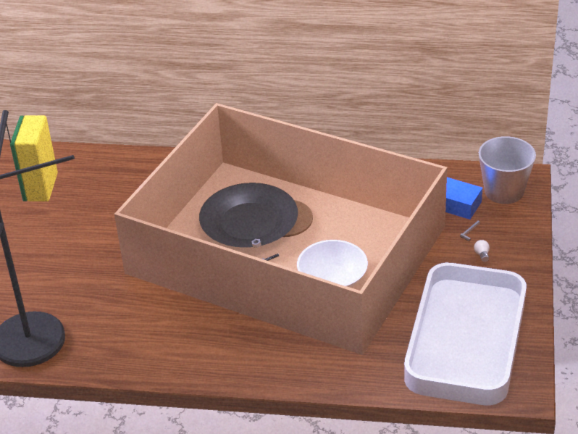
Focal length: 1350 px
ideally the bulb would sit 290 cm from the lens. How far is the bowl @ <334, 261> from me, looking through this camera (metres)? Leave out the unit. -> 2.04
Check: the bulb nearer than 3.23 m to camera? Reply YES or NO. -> YES
